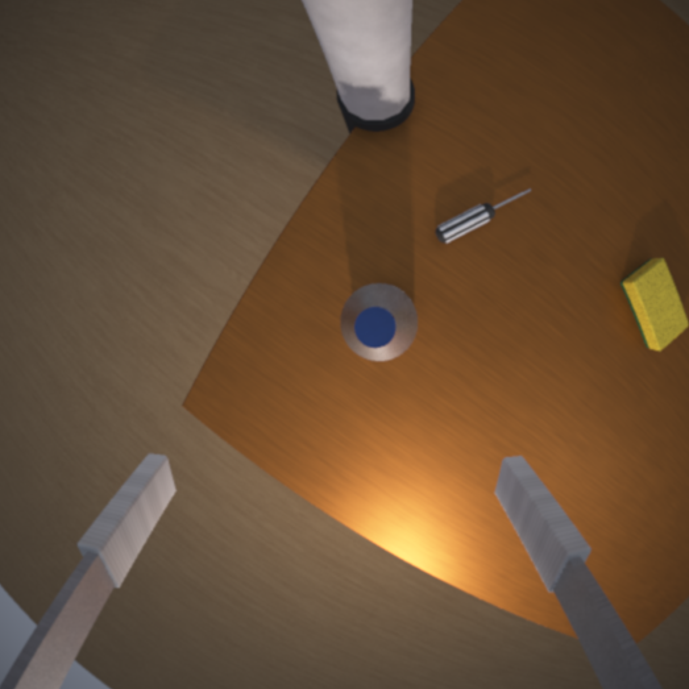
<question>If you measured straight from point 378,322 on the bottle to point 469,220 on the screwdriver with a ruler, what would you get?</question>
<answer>About 17.9 centimeters, straight-line.</answer>
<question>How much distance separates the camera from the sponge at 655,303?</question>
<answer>That's 32.1 centimeters.</answer>
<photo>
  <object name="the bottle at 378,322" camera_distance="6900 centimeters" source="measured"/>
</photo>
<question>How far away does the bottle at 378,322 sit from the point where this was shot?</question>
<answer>Roughly 26.5 centimeters. The 6900 centimeters figure must have the wrong number or unit.</answer>
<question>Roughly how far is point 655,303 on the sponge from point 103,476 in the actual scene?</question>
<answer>Roughly 194 centimeters.</answer>
